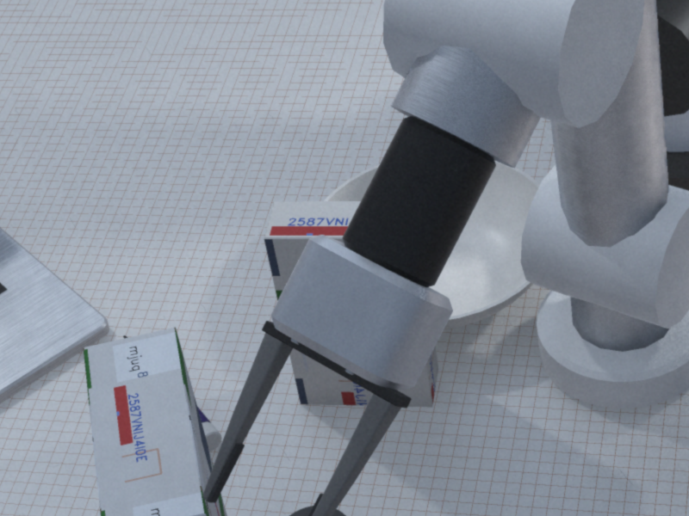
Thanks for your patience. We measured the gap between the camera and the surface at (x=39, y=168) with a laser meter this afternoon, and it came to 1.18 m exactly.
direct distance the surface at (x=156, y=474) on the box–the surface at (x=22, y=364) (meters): 0.29
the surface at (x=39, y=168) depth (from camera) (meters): 1.18
